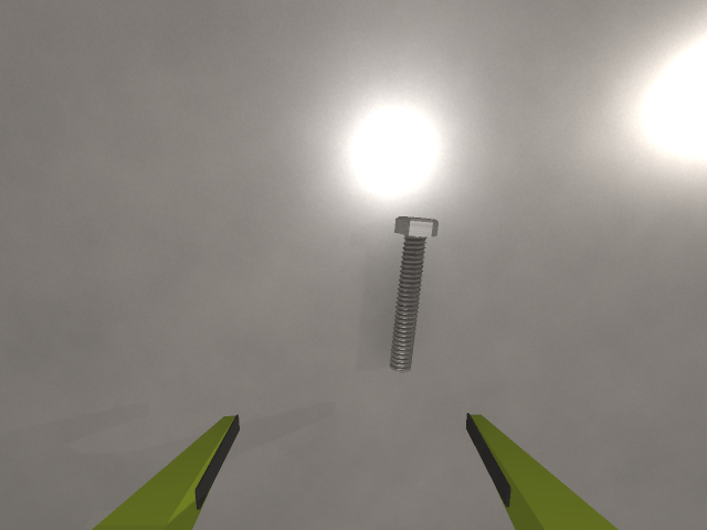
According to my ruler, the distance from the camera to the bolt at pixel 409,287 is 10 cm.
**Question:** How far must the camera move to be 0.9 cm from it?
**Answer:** 9.1 cm

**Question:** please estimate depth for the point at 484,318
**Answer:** 11.1 cm

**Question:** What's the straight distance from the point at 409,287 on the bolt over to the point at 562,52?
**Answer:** 8.1 cm

